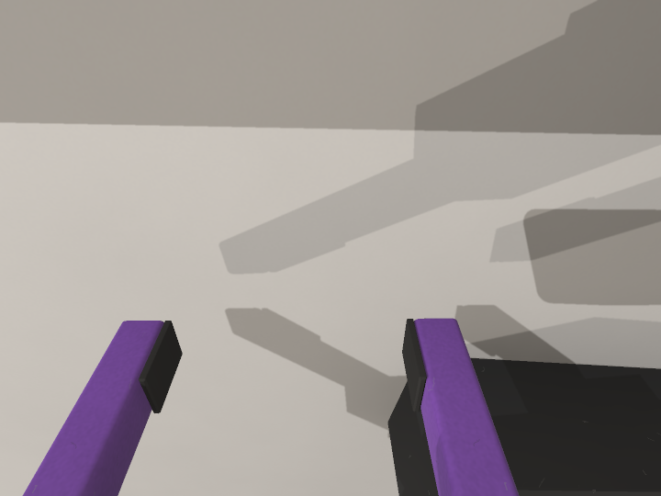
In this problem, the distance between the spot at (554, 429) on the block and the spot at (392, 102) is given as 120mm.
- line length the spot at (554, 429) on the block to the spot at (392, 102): 120mm.
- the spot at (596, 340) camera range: 149mm.
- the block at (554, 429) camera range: 134mm.
